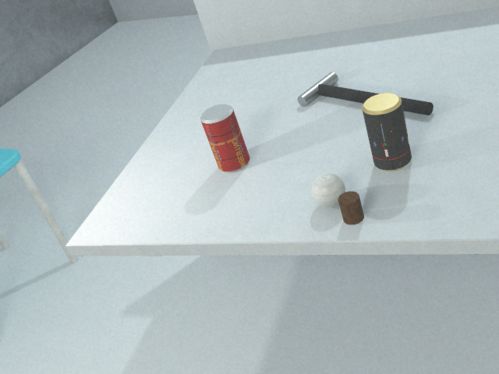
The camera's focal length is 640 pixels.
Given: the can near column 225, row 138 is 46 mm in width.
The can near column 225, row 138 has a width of 46 mm.
